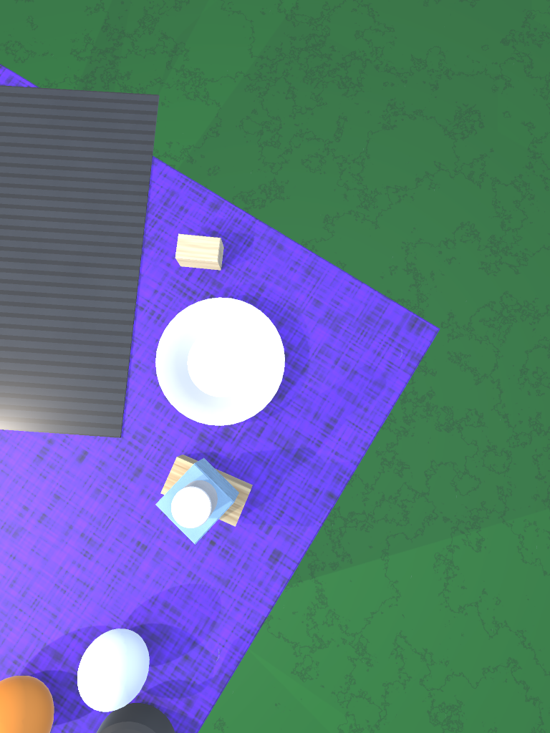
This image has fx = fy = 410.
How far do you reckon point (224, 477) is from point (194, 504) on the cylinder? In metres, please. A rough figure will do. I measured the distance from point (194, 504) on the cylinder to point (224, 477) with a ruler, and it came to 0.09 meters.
0.09 meters

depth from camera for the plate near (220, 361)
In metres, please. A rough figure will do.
0.48 meters

